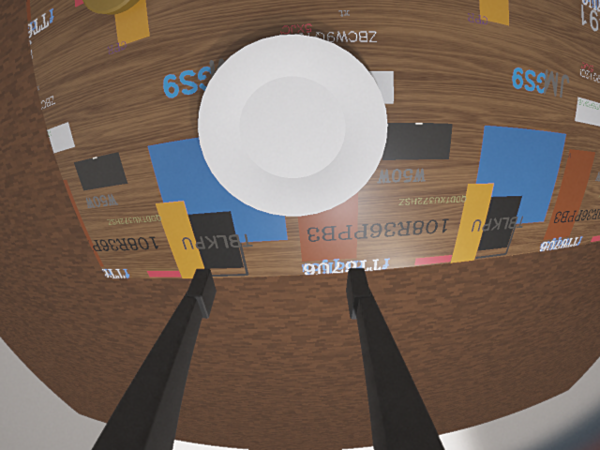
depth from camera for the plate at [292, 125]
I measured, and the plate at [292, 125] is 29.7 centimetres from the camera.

29.7 centimetres

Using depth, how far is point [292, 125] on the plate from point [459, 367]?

273.9 centimetres

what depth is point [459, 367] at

218.3 centimetres

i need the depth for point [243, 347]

196.5 centimetres

